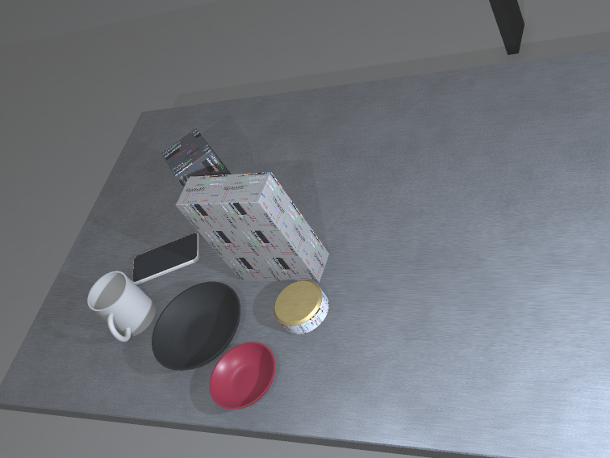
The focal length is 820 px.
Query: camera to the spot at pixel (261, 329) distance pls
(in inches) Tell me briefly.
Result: 52.6 in or so.
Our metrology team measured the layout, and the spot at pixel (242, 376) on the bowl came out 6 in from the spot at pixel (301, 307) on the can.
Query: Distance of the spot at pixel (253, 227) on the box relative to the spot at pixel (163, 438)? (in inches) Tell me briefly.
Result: Straight line: 44.5 in.
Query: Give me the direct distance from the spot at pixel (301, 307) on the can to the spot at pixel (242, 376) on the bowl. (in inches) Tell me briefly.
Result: Straight line: 6 in.
